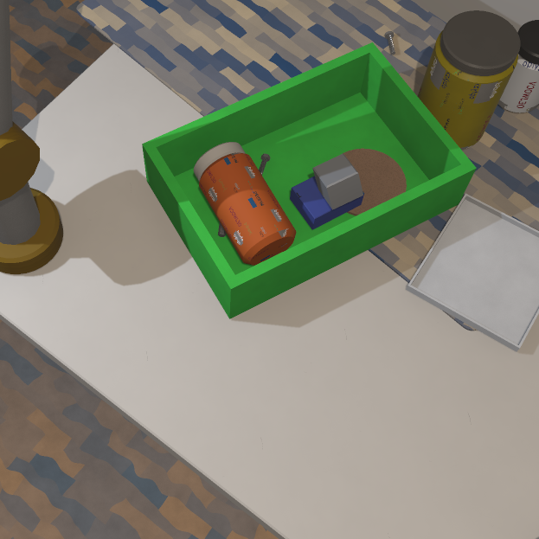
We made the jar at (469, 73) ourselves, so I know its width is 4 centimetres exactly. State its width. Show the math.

Physical size ≈ 4.0 cm (as stated)
There's nothing to calculate: the width is 4.0 cm.
